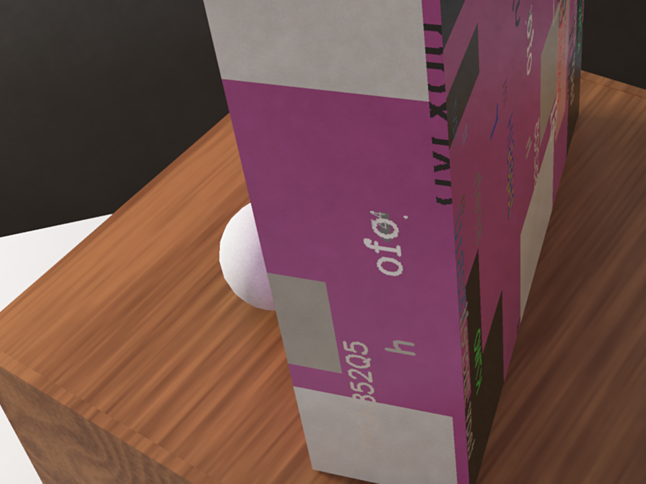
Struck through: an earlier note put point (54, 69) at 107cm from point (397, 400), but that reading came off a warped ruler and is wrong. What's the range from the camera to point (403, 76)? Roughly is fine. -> The depth is 24cm.
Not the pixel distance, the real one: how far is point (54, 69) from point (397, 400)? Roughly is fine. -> Close to 82cm.
